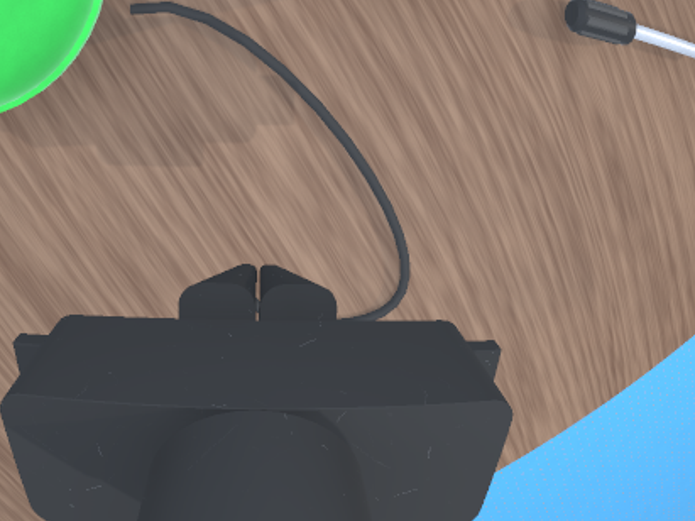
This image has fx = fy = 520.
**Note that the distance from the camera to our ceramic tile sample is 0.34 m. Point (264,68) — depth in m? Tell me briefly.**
About 0.249 m.

